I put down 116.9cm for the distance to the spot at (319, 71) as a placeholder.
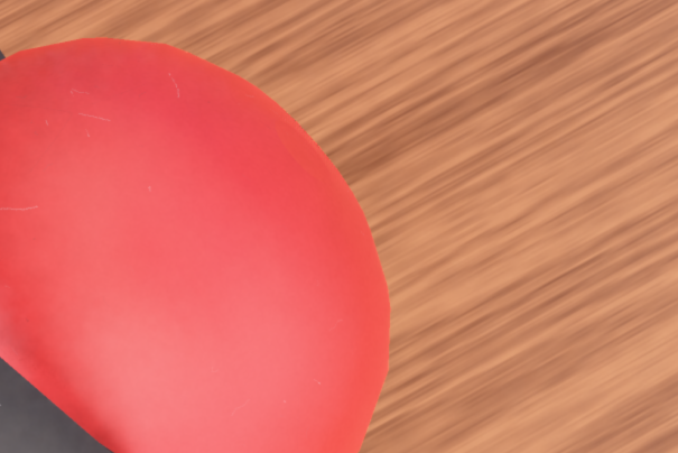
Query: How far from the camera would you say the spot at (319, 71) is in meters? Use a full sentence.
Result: The depth of the spot at (319, 71) is 1.343 m.
